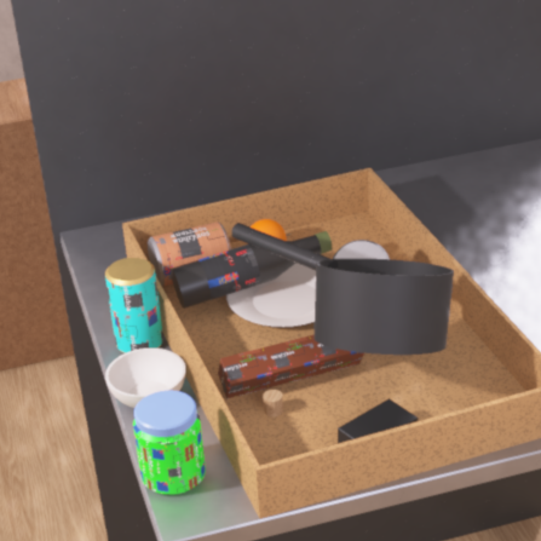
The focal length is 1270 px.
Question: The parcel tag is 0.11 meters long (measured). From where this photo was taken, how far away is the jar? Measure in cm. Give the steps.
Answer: True span ≈ 12.2 cm
Opposite edges: (163, 391), (174, 493)
Span in the image = √((174 - 163)² + (493 - 391)²) = 103 px
Depth = focal length × true span / span in the image = 1270 × 12.2 / 103 = 150.4 cm
